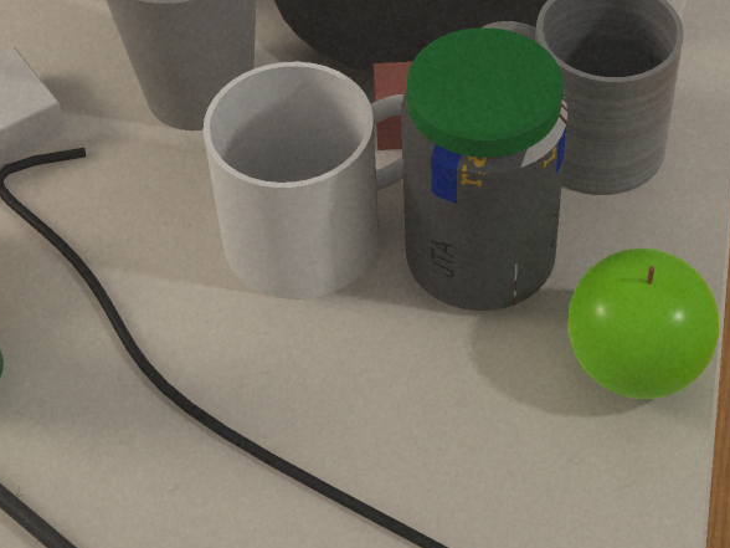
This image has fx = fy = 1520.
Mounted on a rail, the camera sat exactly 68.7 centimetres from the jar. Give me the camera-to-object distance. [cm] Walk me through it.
Depth = 68.7 cm (as stated)
Answer: 68.7 cm
